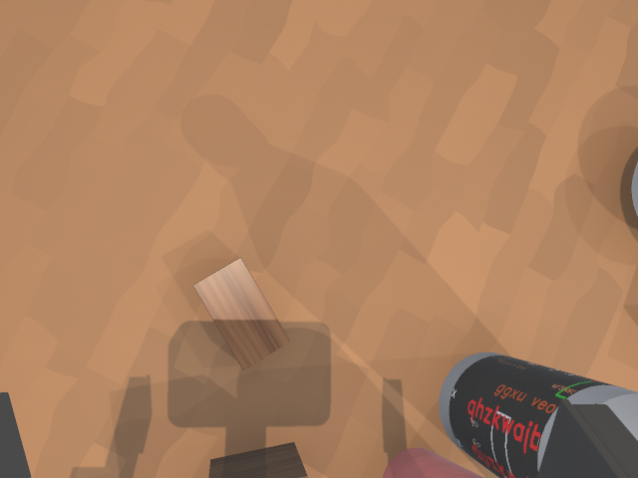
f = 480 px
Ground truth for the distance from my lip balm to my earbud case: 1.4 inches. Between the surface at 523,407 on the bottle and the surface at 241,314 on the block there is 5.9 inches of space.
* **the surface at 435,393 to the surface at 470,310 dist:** 2.3 inches
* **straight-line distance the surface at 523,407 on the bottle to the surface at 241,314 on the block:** 5.9 inches
